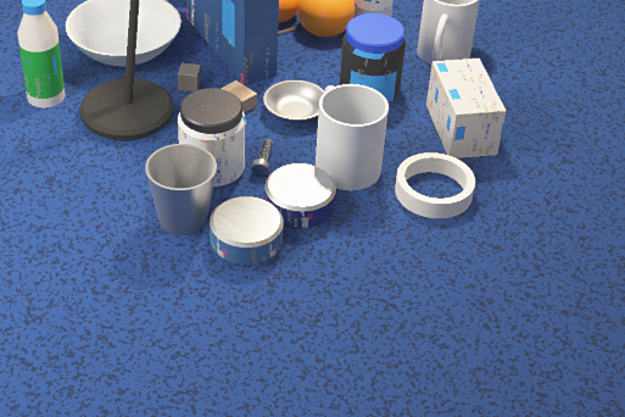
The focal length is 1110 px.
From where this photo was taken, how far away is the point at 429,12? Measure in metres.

Roughly 1.53 m

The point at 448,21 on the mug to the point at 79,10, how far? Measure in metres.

Roughly 0.52 m

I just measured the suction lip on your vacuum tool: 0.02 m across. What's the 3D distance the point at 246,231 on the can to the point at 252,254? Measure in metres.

Roughly 0.03 m

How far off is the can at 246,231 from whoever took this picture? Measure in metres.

Roughly 1.26 m

